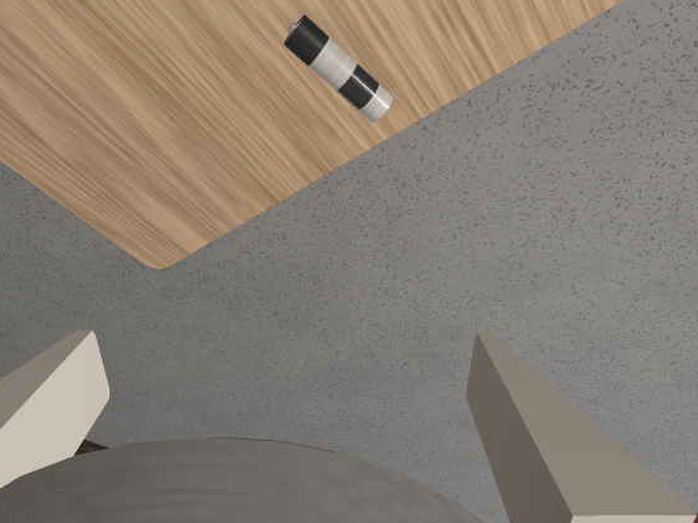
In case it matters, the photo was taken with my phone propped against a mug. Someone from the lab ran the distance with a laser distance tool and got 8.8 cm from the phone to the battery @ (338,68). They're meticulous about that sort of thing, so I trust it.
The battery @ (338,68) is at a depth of 8.8 cm.
